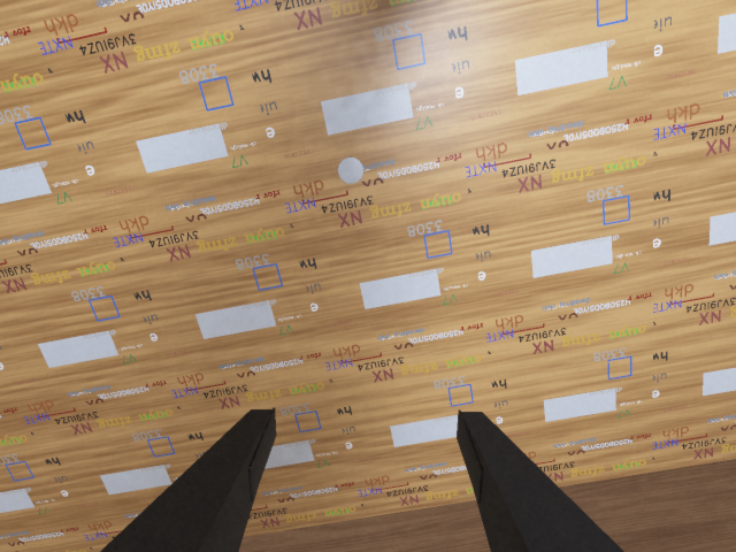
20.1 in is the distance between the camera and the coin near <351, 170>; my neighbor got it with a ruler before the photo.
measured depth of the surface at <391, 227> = 21 in
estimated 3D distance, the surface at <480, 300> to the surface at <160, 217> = 17.2 in
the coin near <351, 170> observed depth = 20.1 in
